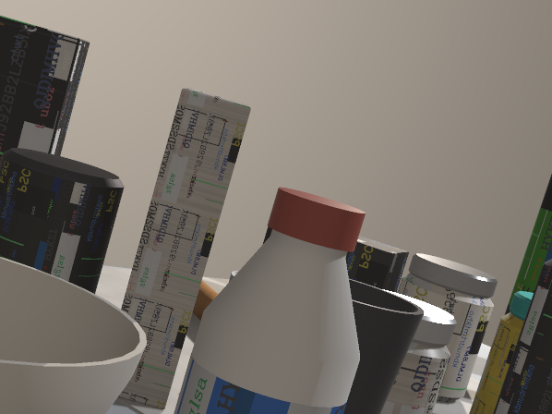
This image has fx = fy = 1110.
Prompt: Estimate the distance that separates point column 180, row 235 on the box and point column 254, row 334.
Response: Approximately 253mm

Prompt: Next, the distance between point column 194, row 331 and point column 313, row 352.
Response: Approximately 480mm

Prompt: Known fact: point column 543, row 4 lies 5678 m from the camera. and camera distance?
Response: It looks closer to 5678mm, so I'd double-check that 5678 m.

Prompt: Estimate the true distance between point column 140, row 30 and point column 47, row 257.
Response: Approximately 4037mm

